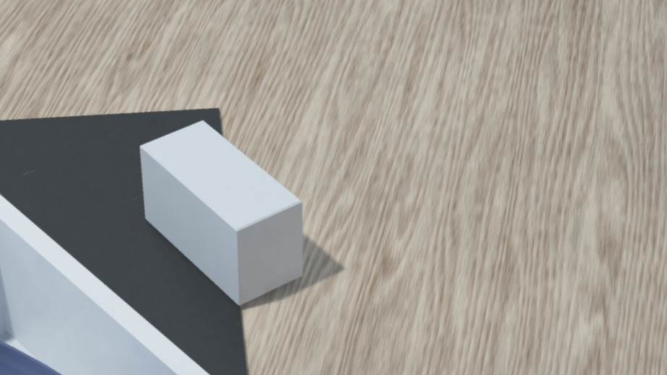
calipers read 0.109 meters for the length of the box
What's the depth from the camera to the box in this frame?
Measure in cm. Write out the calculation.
Actual span = 10.9 cm (as stated)
Edge pixels: (151, 142), (296, 278)
Span in pixels = √((296 - 151)² + (278 - 142)²) = 199 px
Focal length ≈ 1560 px
Distance = focal length · actual span / span in pixels = 1560 · 10.9 / 199 = 85.4 cm
